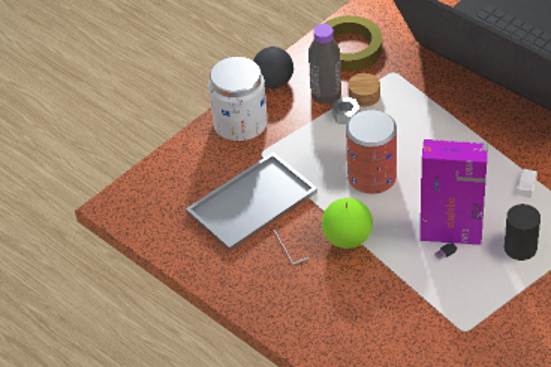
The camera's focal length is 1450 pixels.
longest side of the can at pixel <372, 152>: 0.12 m
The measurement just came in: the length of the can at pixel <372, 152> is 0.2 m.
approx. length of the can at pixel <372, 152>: 0.2 m
